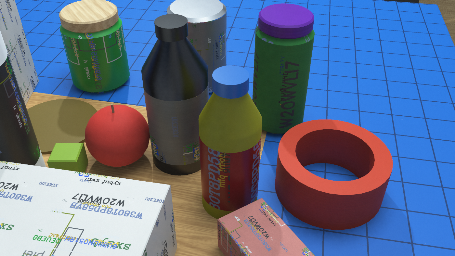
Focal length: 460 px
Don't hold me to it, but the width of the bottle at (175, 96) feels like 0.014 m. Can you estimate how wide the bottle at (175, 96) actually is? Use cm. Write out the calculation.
Depth ≈ 44.3 cm
Edge pixels: (144, 95), (208, 93)
Apparent size = √((208 - 144)² + (95 - 93)²) = 64 px
Real size = depth · apparent size / focal length = 44.3 · 64 / 460 = 6.2 cm
